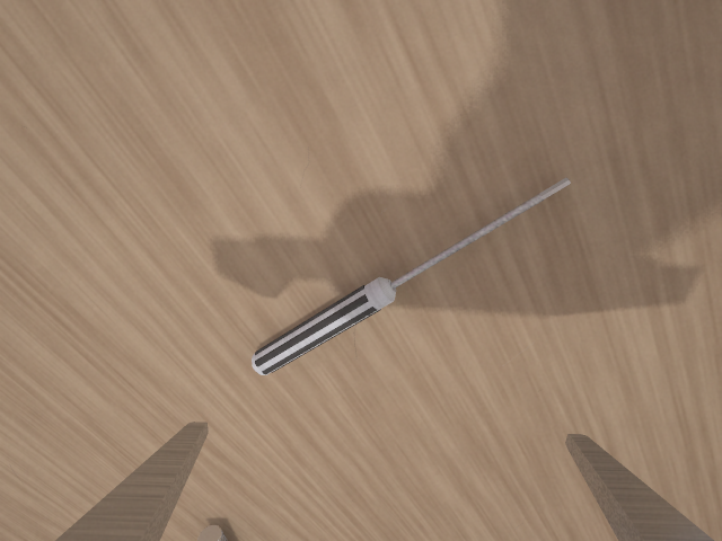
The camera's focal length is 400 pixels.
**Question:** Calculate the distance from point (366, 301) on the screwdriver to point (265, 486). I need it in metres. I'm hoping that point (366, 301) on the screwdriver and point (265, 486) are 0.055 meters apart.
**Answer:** 0.159

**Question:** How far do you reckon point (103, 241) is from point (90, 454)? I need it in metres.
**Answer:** 0.153

